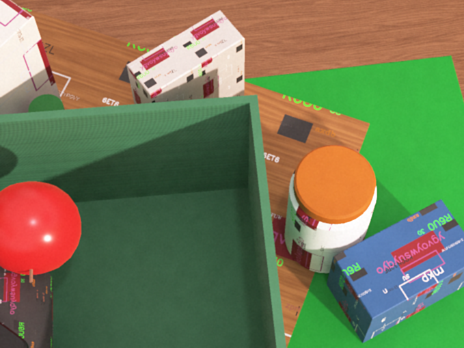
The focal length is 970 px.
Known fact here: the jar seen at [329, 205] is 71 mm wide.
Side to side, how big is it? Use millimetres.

71 mm.

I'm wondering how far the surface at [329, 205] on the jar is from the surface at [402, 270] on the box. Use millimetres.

93 mm.

